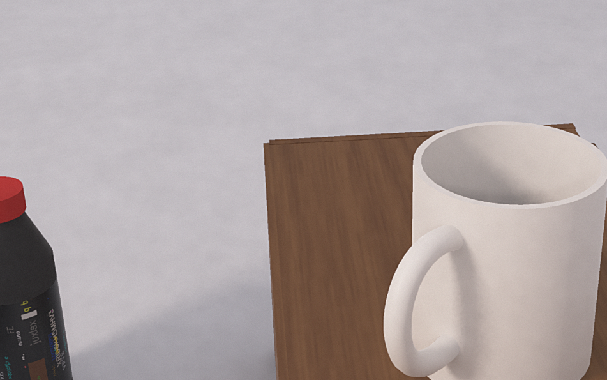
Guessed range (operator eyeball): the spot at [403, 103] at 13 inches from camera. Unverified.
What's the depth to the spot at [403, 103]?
Somewhere near 41.8 inches.
